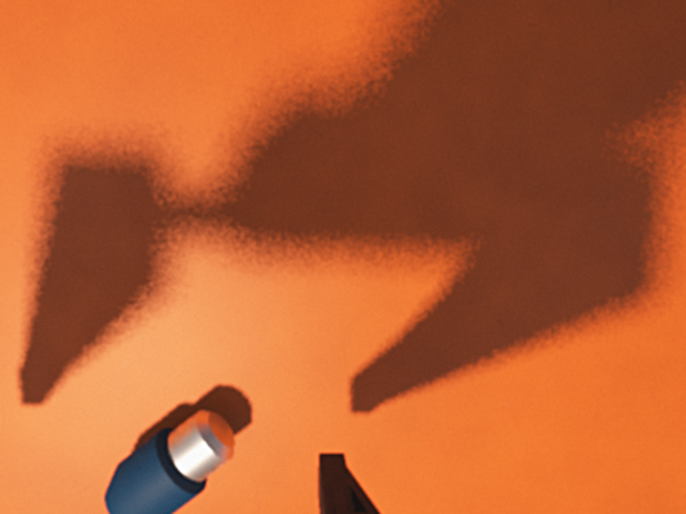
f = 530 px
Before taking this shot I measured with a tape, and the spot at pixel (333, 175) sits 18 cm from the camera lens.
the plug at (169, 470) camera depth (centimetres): 17
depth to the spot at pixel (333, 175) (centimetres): 18
